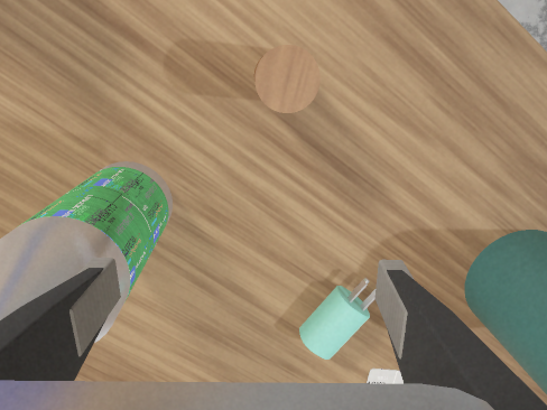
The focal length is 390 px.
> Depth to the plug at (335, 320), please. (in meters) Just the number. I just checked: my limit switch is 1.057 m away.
0.287
